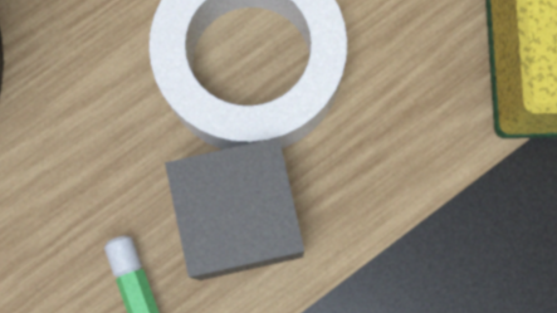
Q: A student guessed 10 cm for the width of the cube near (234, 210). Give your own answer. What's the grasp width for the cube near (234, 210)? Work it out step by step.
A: Depth ~ 21.9 cm
Edge pixels: (177, 222), (291, 197)
Size in the image = sqrt((291 - 177)**2 + (222 - 197)**2) = 117 px
Focal length ~ 920 px
True size = depth * size in the image / focal length = 21.9 * 117 / 920 = 2.8 cm
